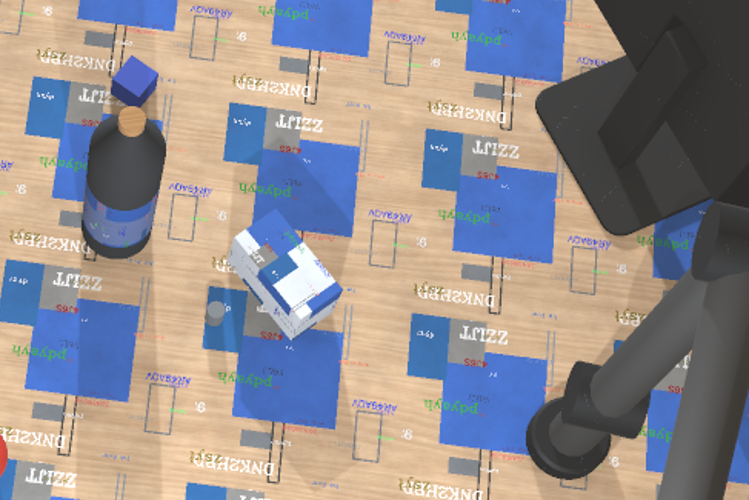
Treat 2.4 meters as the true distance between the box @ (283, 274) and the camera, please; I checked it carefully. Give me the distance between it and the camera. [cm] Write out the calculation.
Depth ≈ 240.0 cm, as given
No estimate is needed, so the answer is 240.0 cm.
